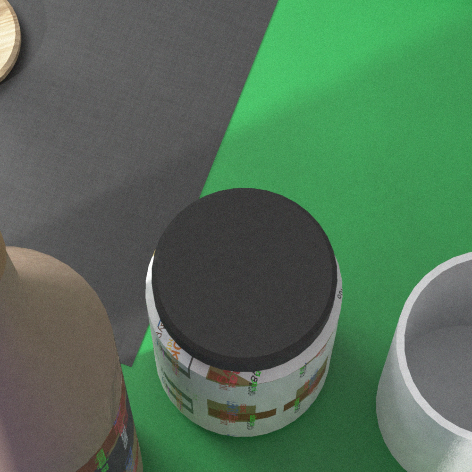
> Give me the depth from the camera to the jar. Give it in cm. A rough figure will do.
63
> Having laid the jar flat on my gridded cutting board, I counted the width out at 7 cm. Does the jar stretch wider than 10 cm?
no
